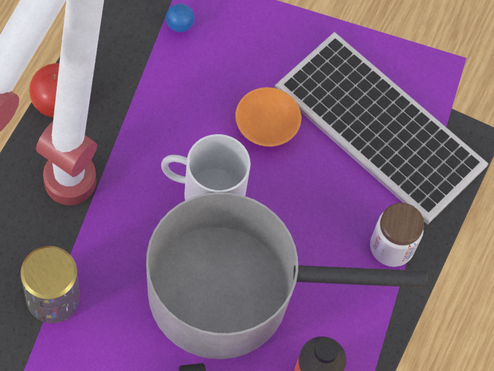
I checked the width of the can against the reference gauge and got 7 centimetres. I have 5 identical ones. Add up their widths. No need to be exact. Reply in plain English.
It works out to 35 centimetres.

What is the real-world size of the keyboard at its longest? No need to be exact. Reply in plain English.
It's 29 centimetres long.

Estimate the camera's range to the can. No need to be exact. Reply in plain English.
It's 183 centimetres away.

